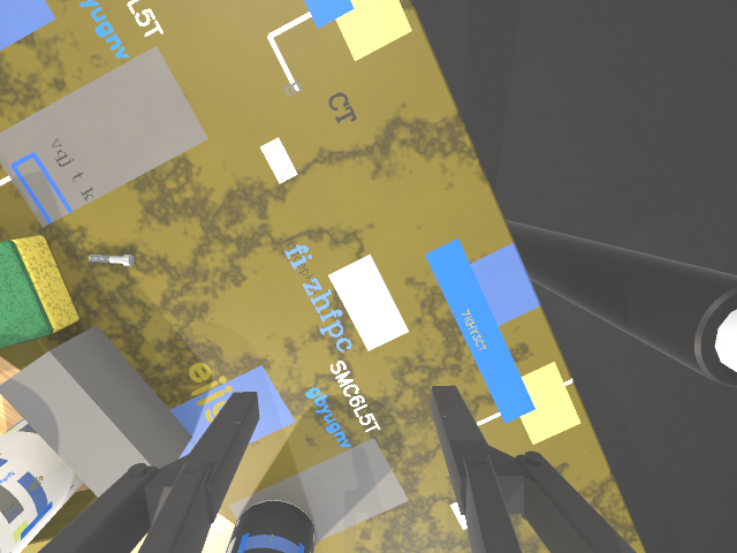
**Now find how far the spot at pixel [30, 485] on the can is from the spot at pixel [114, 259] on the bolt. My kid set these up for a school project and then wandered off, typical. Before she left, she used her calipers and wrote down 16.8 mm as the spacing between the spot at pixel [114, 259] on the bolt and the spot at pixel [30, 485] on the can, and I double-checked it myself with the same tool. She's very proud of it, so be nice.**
It looks closer to 16.8 centimeters, so I'd double-check that 16.8 mm.

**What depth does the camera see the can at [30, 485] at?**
about 30.4 centimeters

